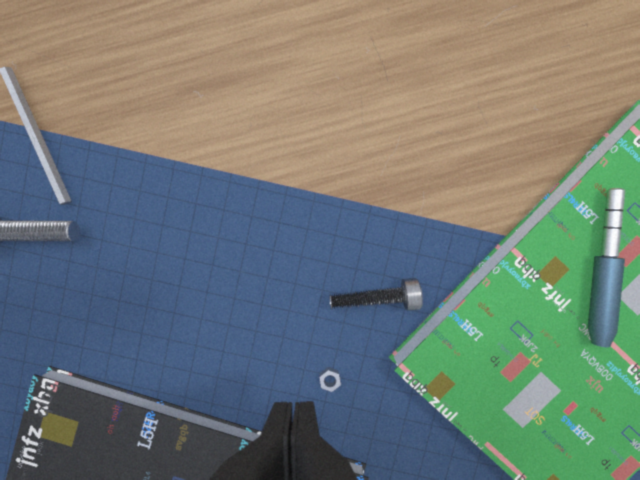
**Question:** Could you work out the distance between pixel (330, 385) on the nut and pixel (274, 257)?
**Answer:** ~7 centimeters

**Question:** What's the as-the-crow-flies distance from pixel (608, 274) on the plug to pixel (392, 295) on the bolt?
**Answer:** ~9.1 centimeters

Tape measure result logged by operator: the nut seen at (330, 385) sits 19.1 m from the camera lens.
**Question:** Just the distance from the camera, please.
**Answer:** Roughly 19.1 centimeters. The 19.1 m figure must have the wrong number or unit.

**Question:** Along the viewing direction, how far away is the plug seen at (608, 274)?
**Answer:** ~16.2 centimeters

